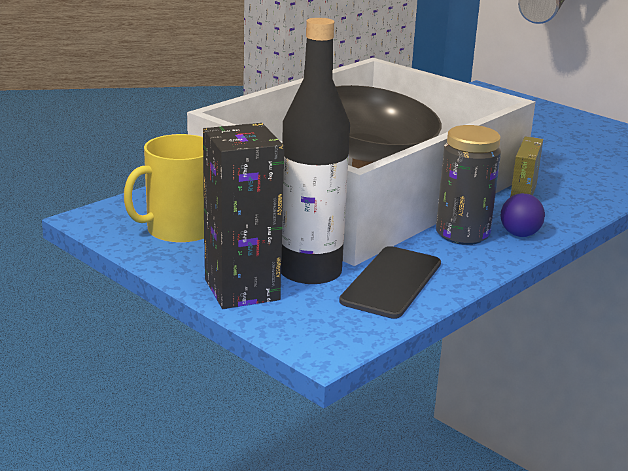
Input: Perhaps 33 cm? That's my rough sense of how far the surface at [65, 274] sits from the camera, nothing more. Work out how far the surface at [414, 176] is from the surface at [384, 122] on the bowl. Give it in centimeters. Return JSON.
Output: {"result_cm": 24.9}
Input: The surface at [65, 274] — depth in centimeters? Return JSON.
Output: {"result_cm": 282.2}
